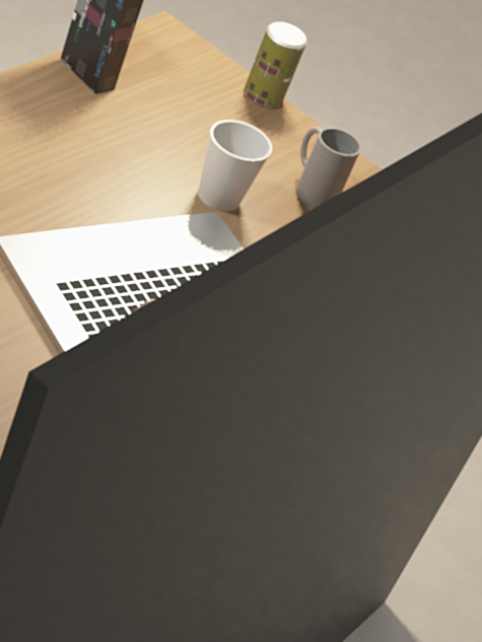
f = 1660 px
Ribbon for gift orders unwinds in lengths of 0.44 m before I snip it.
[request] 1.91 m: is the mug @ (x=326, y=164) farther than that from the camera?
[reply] yep
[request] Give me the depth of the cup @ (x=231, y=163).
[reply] about 2.3 m
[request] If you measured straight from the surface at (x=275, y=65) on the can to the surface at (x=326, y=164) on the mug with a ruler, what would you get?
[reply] about 0.24 m
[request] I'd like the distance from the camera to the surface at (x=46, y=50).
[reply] about 3.89 m
